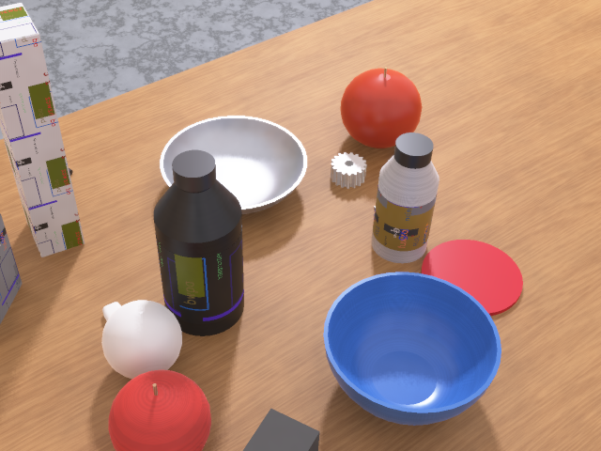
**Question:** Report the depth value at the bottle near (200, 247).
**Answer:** 580 mm.

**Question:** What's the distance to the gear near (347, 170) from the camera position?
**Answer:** 774 mm.

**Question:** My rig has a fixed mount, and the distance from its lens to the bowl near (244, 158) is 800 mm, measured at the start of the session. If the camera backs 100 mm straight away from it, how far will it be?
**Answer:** 900 mm.

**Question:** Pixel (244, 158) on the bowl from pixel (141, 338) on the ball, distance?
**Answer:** 271 mm.

